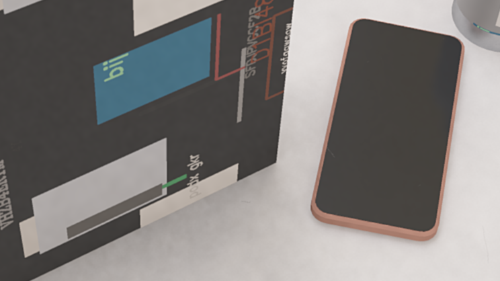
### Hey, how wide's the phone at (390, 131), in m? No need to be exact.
The physical width of the phone at (390, 131) comes out to 0.07 meters.

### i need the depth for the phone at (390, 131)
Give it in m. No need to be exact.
In camera coordinates, the phone at (390, 131) has a depth of 0.76 meters.

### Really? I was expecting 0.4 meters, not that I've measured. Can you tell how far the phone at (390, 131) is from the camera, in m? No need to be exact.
The camera sees the phone at (390, 131) at a depth of 0.76 meters.

